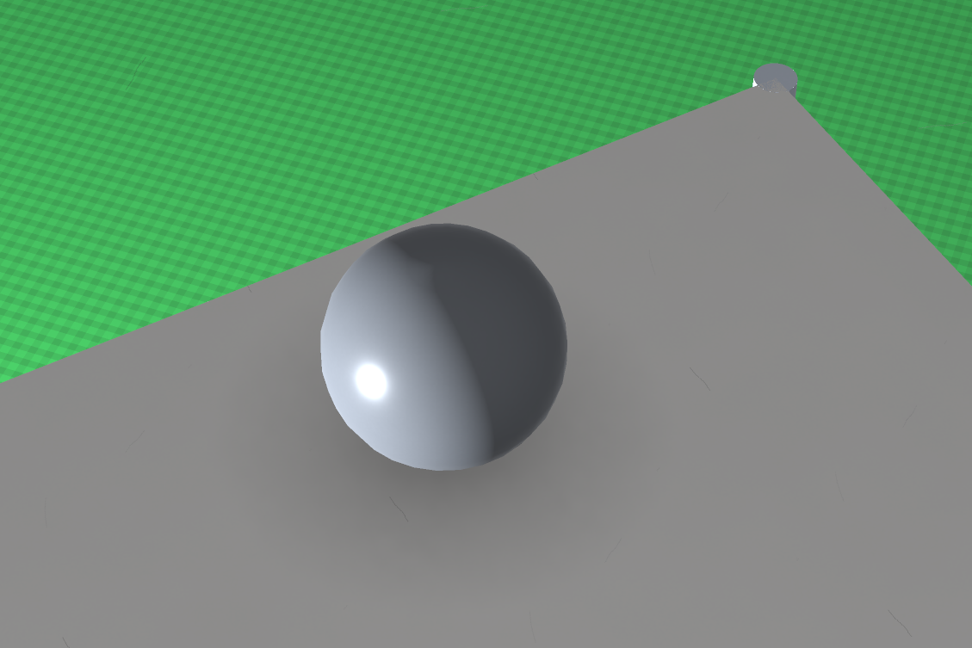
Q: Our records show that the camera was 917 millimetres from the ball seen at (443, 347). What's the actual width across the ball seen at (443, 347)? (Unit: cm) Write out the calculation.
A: Distance from the camera = 91.7 cm (given)
Edges: (321, 347), (566, 347)
Apparent span = 566 - 321 = 245 px
Focal length: about 2600 px
Real span = distance from the camera * apparent span / focal length = 91.7 * 245 / 2600 = 8.6 cm
